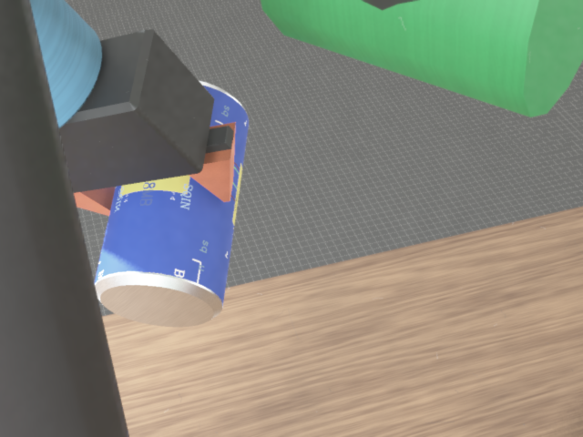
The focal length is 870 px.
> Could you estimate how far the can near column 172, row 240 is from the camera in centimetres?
about 42.8 centimetres
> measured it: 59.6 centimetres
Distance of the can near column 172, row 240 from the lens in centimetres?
59.6 centimetres
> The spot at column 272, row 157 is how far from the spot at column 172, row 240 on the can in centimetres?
about 202.5 centimetres
